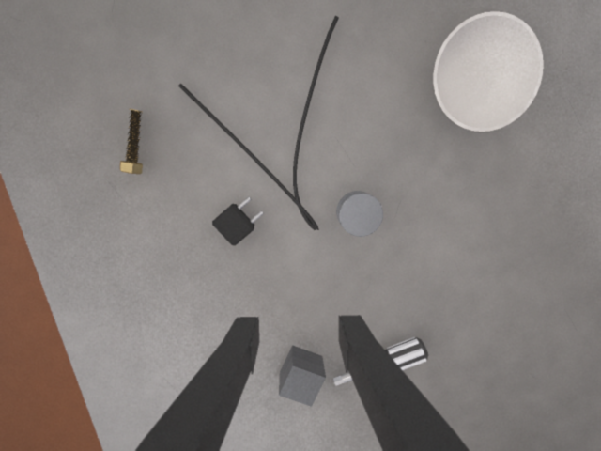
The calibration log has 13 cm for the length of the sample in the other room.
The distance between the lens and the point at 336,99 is 32 cm.
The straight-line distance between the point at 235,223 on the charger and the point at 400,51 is 23 cm.
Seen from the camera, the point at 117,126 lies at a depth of 32 cm.
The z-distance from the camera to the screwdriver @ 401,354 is 36 cm.
